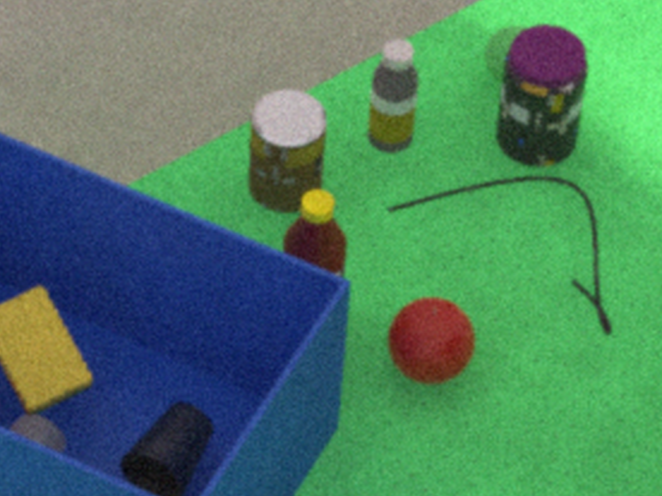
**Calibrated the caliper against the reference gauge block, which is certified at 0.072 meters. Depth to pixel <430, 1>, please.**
4.3 meters

